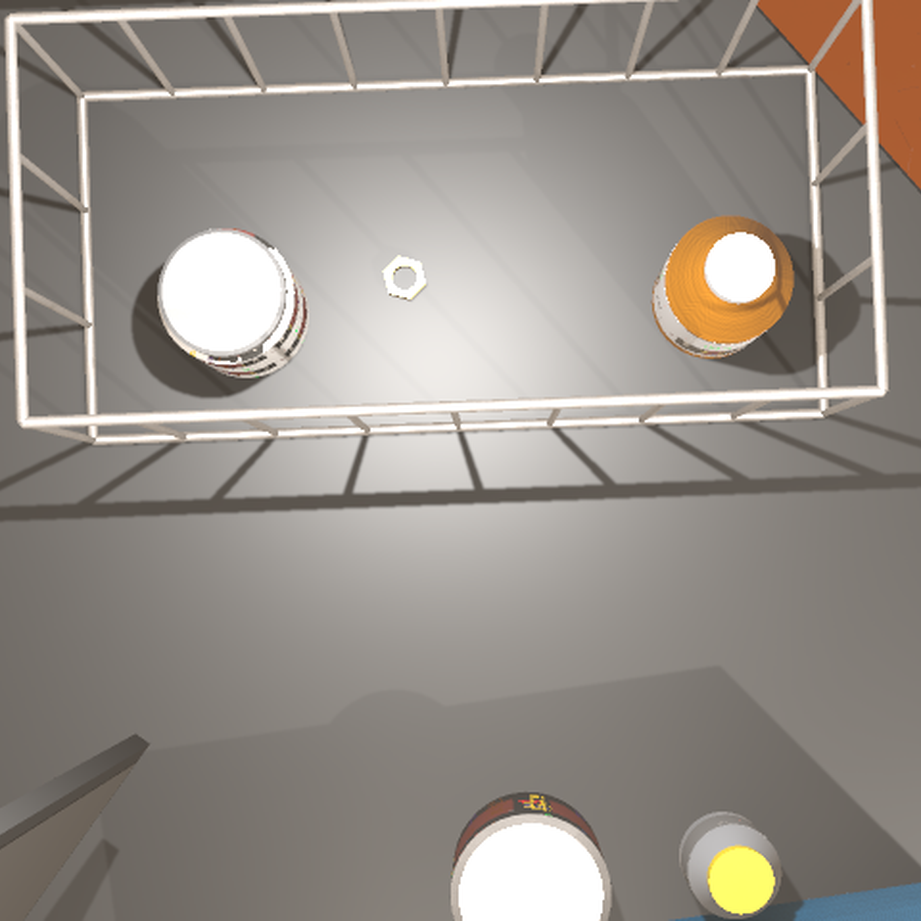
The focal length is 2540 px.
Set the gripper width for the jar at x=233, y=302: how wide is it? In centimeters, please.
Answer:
around 6 centimeters
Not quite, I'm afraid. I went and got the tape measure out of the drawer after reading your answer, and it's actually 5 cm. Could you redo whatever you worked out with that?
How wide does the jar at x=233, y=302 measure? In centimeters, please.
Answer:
5 centimeters
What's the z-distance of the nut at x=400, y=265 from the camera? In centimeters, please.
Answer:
around 105.6 centimeters
